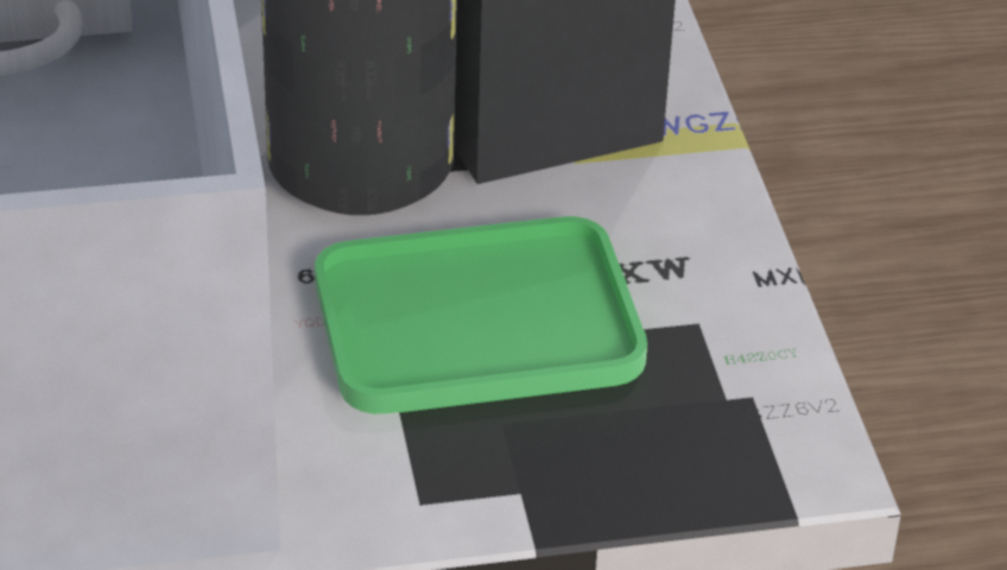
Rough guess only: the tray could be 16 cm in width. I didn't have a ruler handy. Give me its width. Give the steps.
Depth ~ 103.2 cm
Opposite edges: (327, 332), (630, 294)
Size in the image = sqrt((630 - 327)**2 + (332 - 294)**2) = 305 px
Focal length ~ 2590 px
Physical size = depth * size in the image / focal length = 103.2 * 305 / 2590 = 12.2 cm
